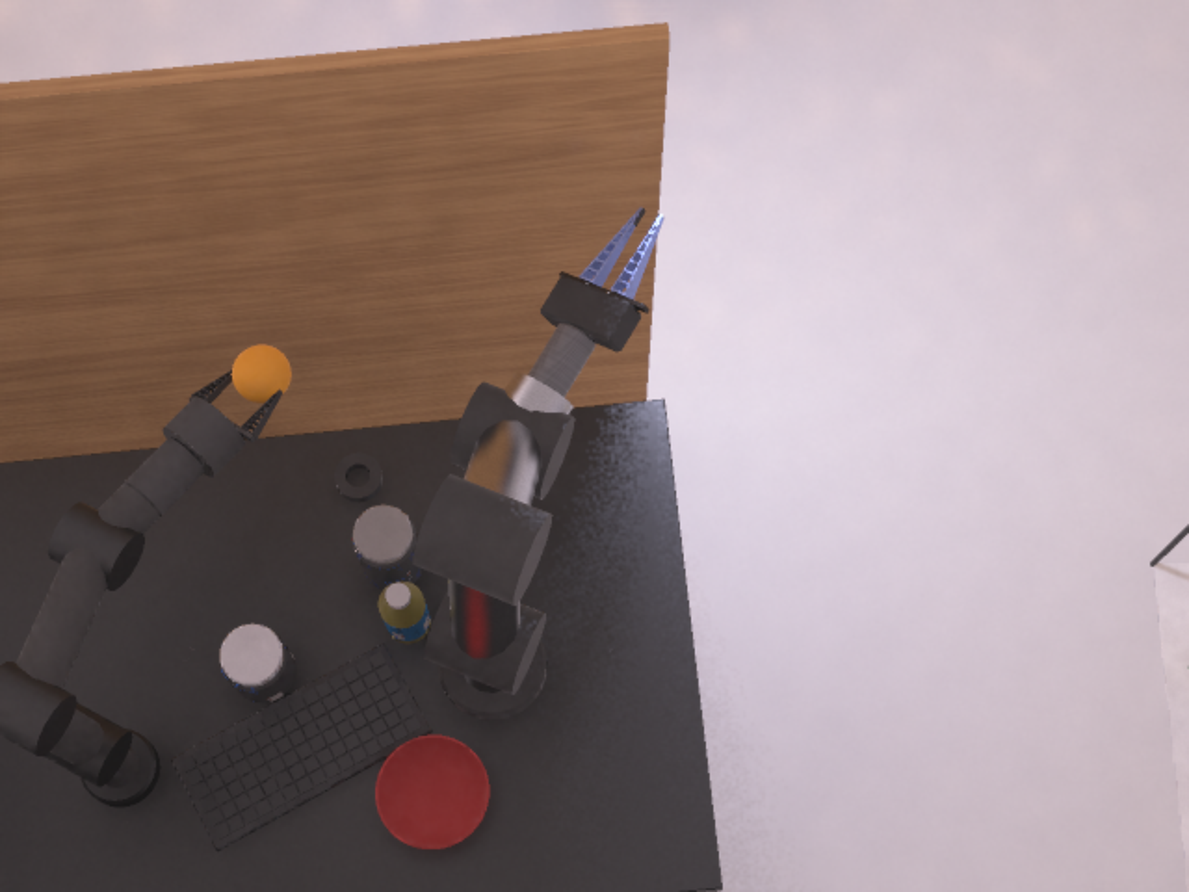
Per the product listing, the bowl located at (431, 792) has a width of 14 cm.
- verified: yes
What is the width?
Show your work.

Real size = 14.0 cm (as stated)
So the width is 14.0 cm.
